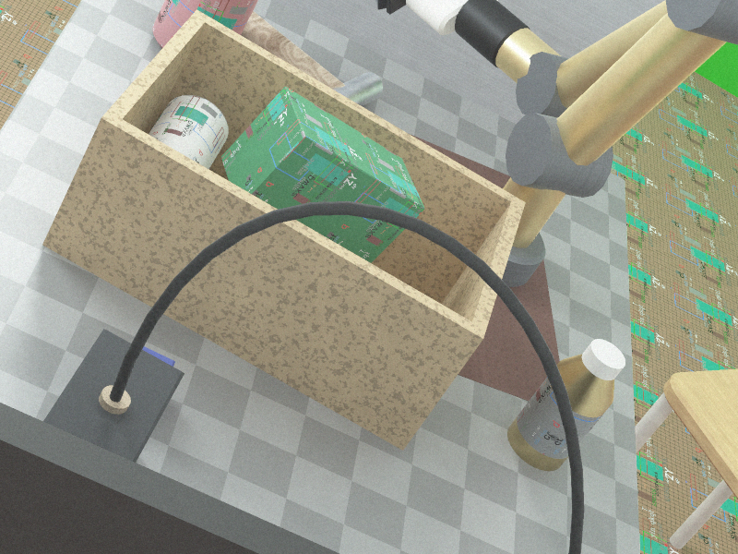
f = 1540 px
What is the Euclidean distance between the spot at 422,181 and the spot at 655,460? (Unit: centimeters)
About 187.9 centimetres.
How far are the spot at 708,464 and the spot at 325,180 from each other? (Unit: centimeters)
About 213.3 centimetres.
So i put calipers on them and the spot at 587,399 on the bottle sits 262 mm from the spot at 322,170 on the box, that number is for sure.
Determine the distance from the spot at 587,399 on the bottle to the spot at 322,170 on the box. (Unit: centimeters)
26.2 centimetres.
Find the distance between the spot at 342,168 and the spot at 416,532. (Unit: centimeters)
About 25.9 centimetres.
